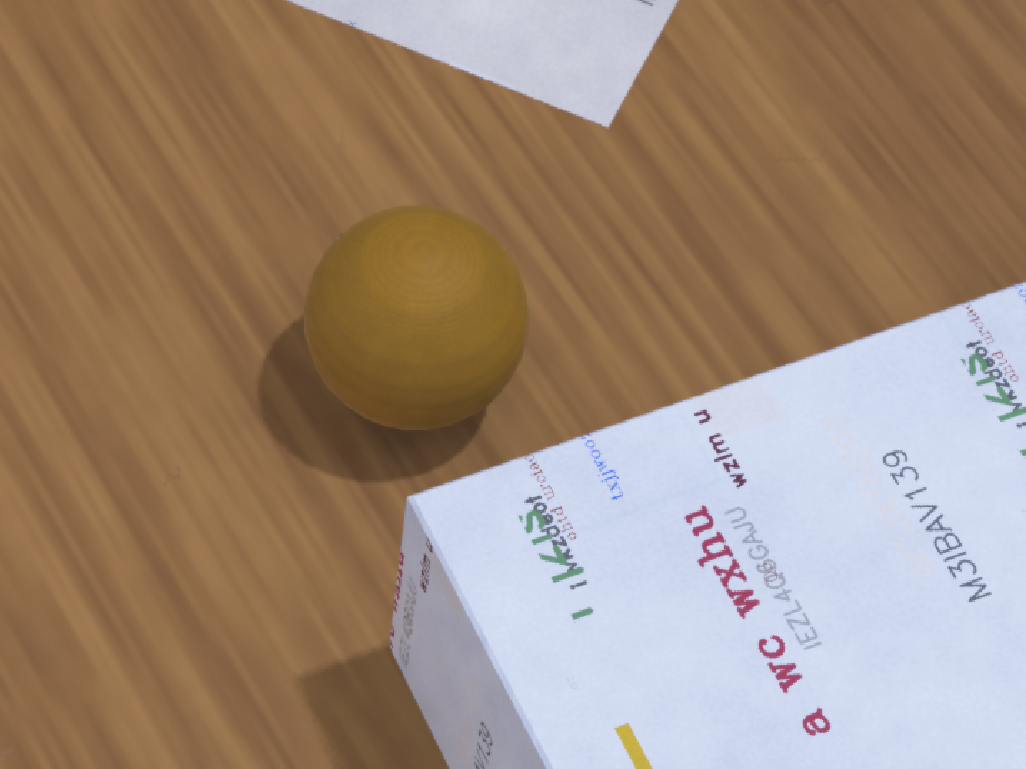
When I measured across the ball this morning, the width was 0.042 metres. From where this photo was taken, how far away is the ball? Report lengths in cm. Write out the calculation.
Actual size ≈ 4.2 cm (your figure)
Edge pixels: (305, 318), (528, 318)
Size in the image = 528 - 305 = 223 px
Focal length ≈ 3150 px
Depth = focal length * actual size / size in the image = 3150 * 4.2 / 223 = 59.3 cm
